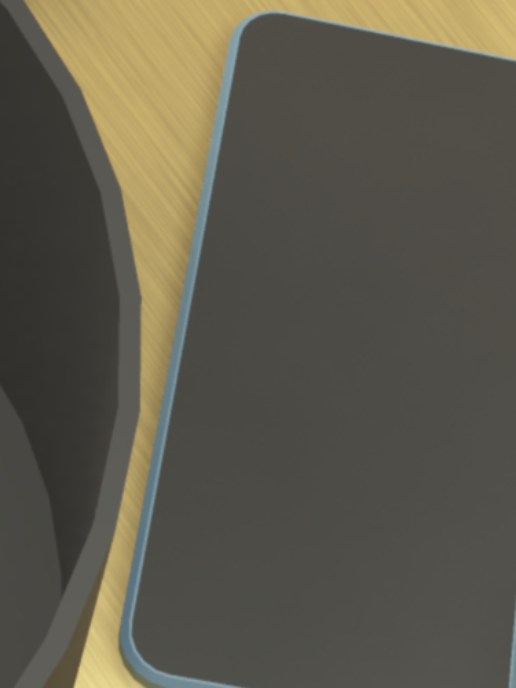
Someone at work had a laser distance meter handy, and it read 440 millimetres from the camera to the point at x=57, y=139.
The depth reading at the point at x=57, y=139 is 440 millimetres.
